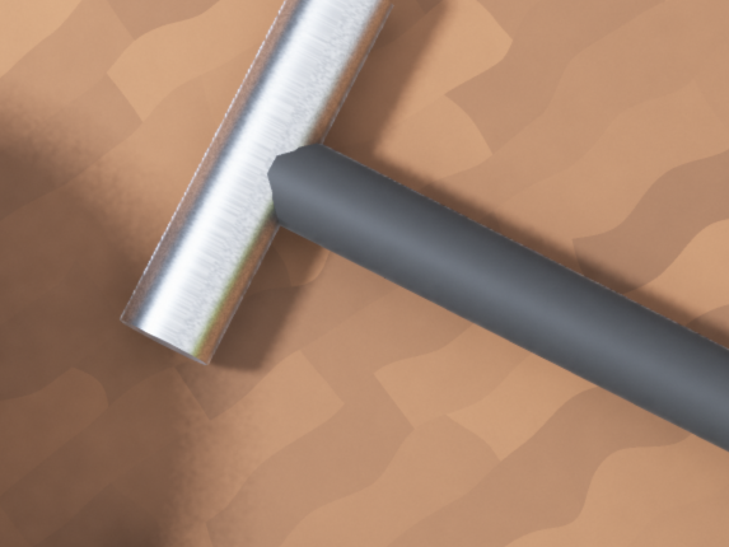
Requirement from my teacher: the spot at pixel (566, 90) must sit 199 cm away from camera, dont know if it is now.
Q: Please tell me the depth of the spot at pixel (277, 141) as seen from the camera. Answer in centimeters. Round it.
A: about 131 cm
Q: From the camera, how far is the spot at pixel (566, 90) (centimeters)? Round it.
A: about 134 cm
